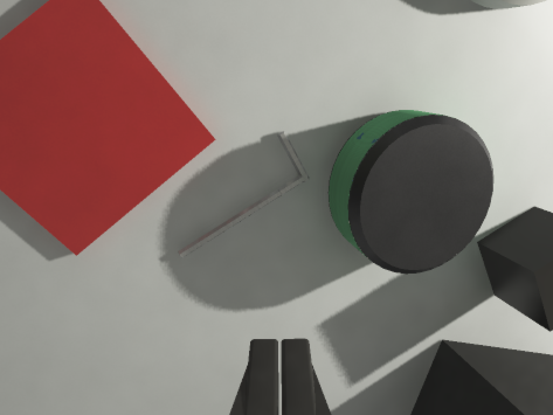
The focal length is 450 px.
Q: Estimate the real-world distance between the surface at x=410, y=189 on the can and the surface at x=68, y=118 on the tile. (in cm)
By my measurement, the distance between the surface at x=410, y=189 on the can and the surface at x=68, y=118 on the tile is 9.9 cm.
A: 9.9
